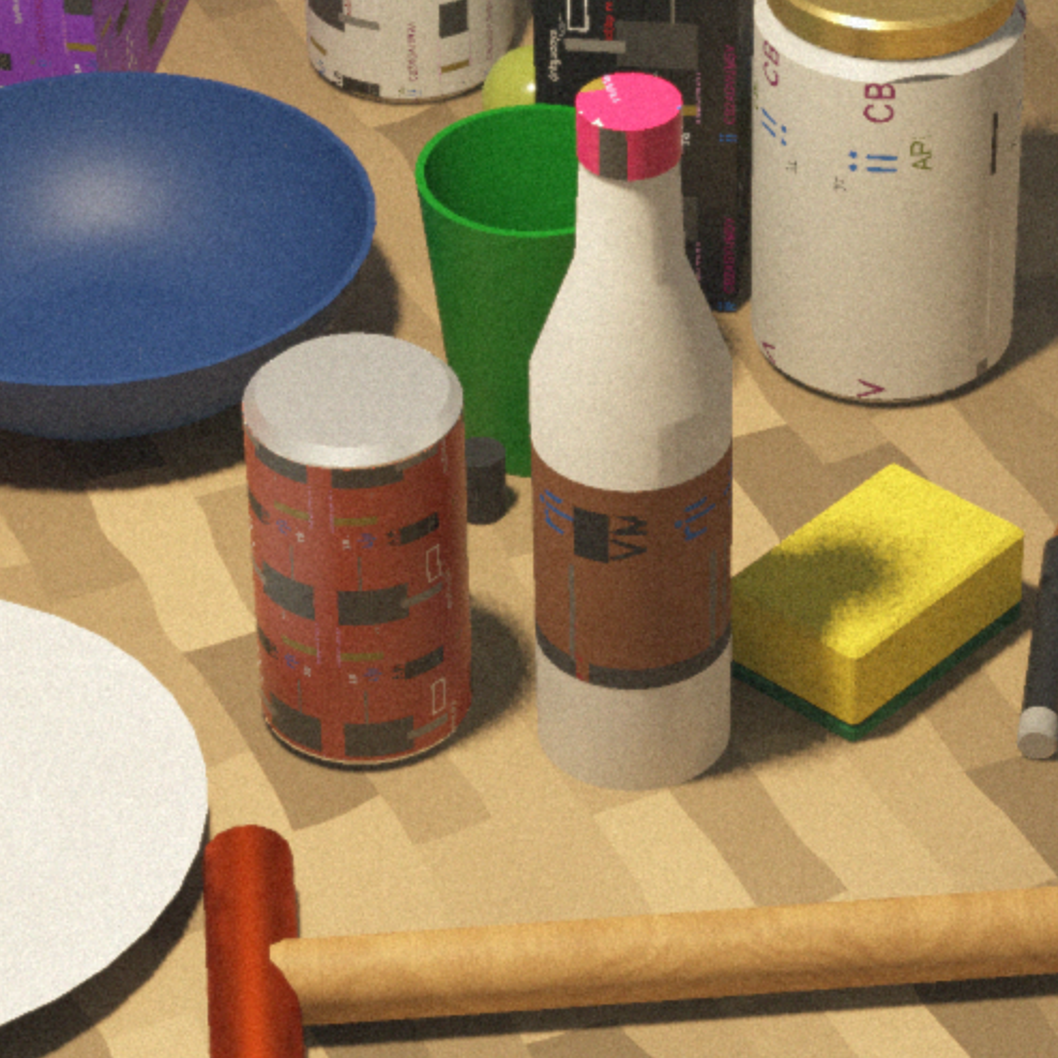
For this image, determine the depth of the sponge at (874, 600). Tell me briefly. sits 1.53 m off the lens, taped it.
The sponge at (874, 600) has a depth from the camera of 1.53 m.
